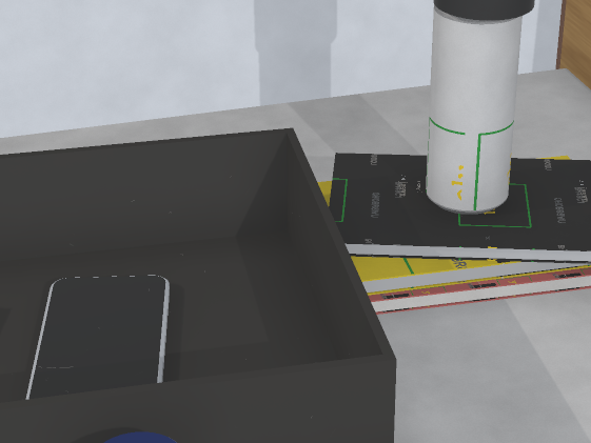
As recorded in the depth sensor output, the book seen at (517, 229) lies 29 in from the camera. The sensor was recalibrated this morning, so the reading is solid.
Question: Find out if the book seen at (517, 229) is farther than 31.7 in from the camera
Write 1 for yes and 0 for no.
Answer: 0

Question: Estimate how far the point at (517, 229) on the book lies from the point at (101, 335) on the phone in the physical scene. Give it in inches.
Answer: 9 in

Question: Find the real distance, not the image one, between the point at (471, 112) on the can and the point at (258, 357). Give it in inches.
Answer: 6.8 in

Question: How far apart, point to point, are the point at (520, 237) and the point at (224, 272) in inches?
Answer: 6.4 in

